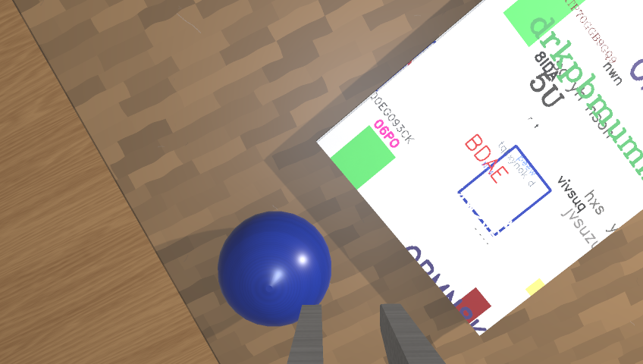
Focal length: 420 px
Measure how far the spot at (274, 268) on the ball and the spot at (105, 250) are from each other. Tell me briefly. Estimated: 101.4 centimetres.
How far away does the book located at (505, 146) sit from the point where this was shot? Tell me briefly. Roughly 25.9 centimetres from the viewpoint.
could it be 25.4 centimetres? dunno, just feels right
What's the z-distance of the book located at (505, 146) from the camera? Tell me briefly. Approximately 25.9 centimetres.
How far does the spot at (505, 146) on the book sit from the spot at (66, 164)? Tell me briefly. I get 108.4 centimetres.
